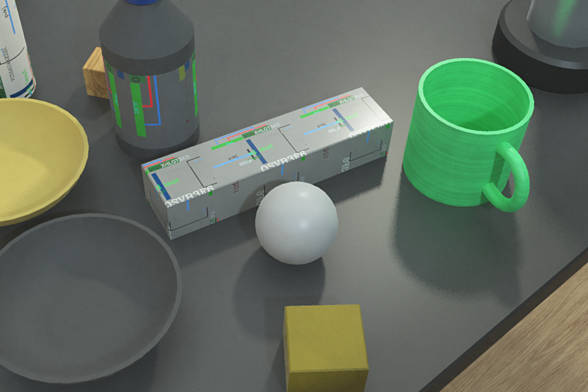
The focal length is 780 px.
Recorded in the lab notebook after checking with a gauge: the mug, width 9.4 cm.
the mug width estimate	9.4 cm
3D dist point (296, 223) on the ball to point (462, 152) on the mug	15.7 cm
